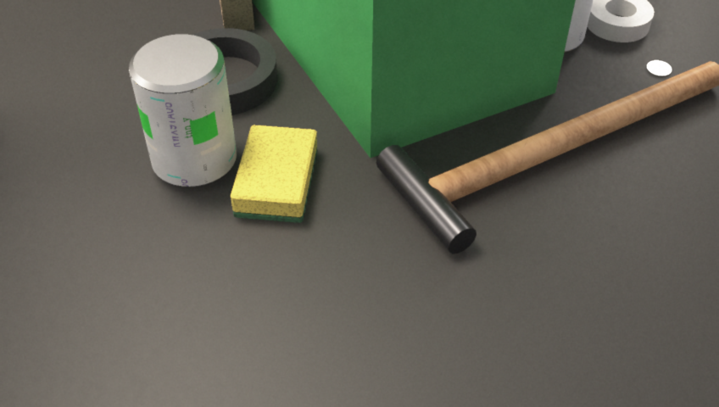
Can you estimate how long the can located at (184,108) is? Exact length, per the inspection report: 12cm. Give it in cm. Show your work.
Actual span = 12.0 cm (from the question)
There's nothing to calculate: the length is 12.0 cm.
